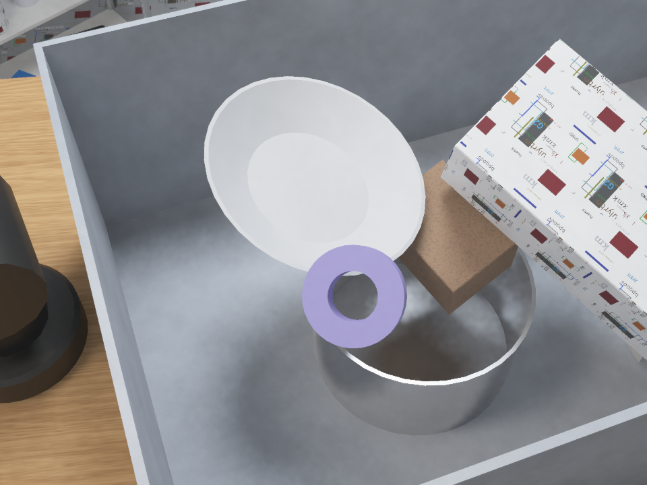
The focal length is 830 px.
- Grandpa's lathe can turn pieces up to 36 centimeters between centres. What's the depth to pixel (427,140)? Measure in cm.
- 84.2 centimeters or so.
